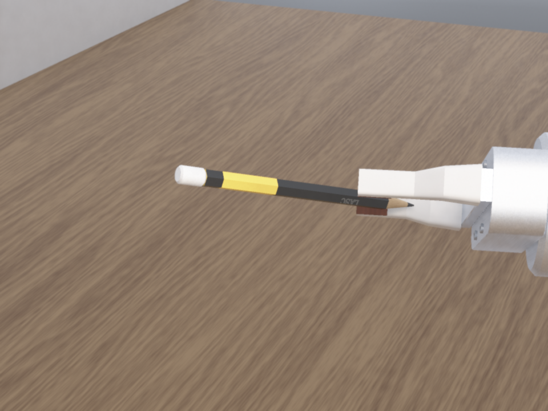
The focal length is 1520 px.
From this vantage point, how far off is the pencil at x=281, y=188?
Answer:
755 millimetres
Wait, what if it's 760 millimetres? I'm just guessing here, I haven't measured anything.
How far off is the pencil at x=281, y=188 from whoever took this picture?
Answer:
755 millimetres
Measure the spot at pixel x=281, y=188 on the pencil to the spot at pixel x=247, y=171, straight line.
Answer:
2994 millimetres
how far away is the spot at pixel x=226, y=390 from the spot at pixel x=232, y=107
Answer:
1682 millimetres
